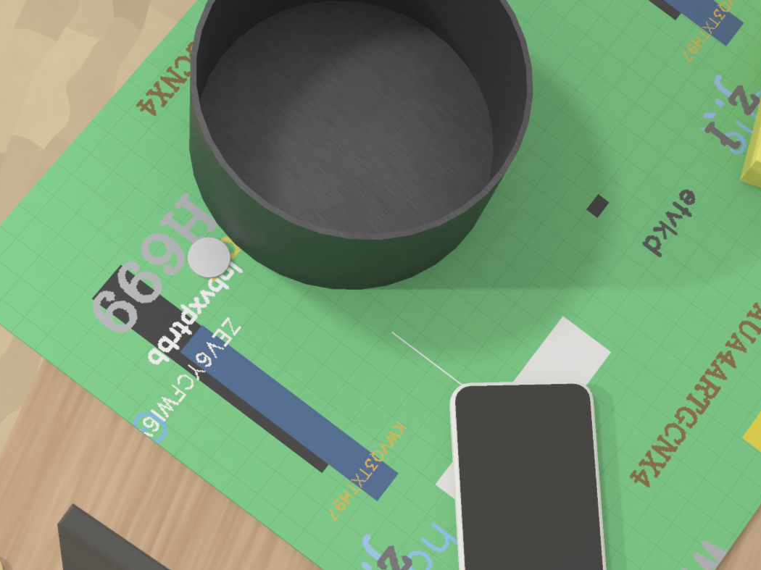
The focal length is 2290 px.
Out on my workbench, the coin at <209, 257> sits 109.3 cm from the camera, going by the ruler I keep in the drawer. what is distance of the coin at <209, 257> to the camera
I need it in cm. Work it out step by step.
Distance from the camera = 109.3 cm, as given
So the depth is 109.3 cm.
